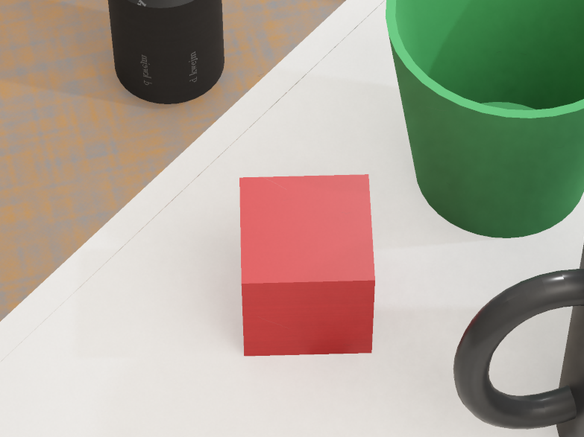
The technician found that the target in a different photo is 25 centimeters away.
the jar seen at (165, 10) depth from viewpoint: 115 centimeters
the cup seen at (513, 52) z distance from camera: 74 centimeters
